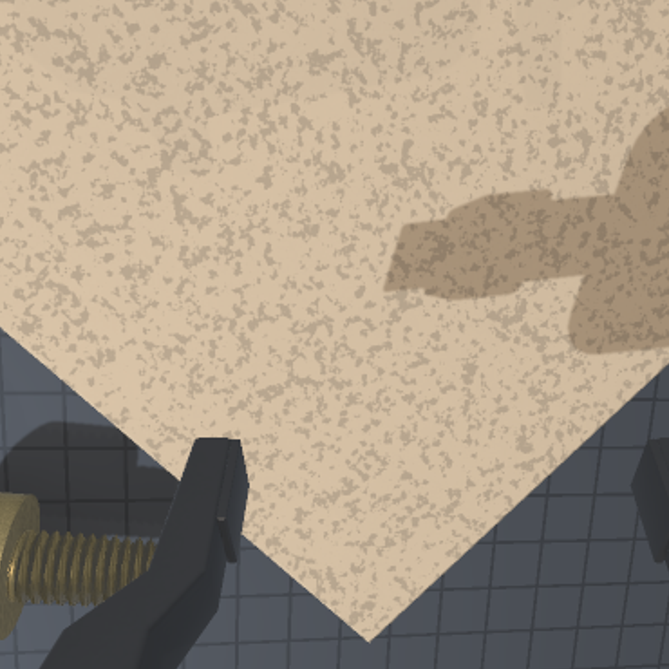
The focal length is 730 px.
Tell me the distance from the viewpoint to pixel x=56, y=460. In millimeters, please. 219 mm
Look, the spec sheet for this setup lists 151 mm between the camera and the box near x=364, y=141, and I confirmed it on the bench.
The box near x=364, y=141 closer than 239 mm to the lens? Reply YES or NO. YES
